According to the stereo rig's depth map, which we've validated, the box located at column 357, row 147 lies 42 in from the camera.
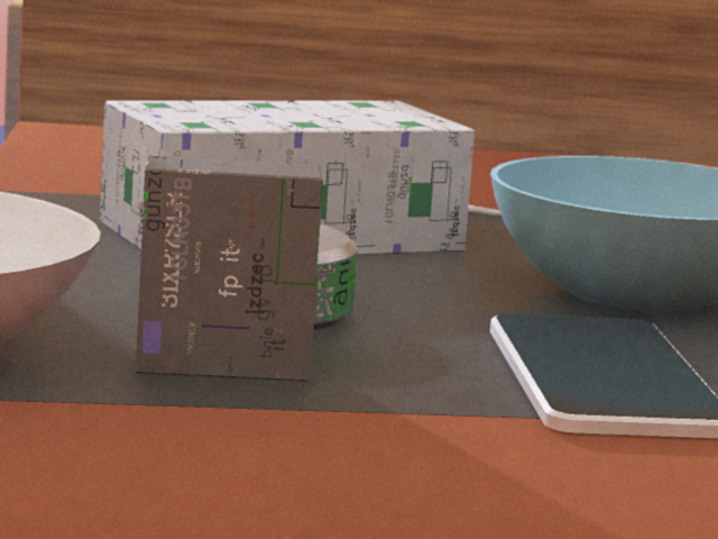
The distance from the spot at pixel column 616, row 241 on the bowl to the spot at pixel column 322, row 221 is 6.7 in.
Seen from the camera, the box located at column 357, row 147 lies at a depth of 42 in.
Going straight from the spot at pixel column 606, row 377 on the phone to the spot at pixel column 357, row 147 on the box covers 10 in.
